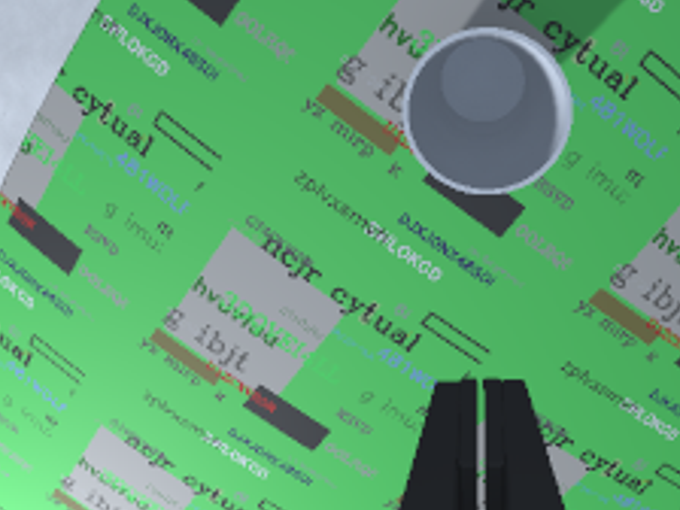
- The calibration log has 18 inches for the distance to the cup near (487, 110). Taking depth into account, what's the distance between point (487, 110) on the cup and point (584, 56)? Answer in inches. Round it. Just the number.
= 3
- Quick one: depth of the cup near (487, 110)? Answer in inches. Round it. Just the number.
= 18
